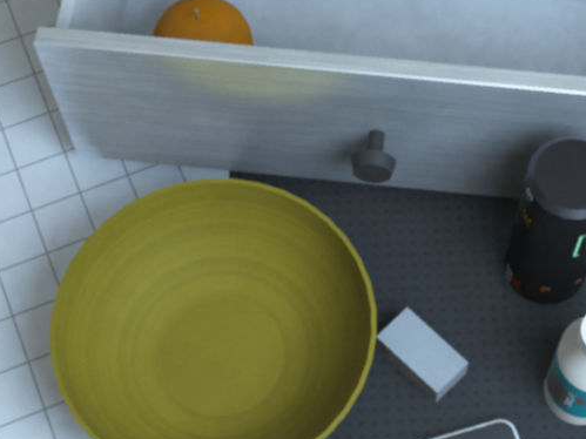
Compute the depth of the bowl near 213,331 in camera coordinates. Close to 0.846 meters.
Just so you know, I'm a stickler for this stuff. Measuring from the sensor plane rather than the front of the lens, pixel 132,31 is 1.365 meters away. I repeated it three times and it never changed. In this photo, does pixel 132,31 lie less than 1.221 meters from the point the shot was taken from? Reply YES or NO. NO
